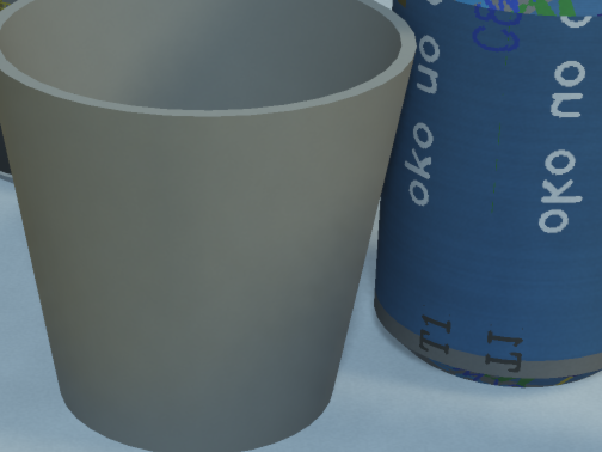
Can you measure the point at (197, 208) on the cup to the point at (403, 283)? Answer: About 7.8 cm.
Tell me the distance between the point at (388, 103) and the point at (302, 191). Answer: About 2.5 cm.
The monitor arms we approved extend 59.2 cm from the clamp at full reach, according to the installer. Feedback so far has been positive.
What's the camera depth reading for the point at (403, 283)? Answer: About 38.8 cm.
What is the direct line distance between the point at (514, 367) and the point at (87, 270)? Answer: About 10 cm.
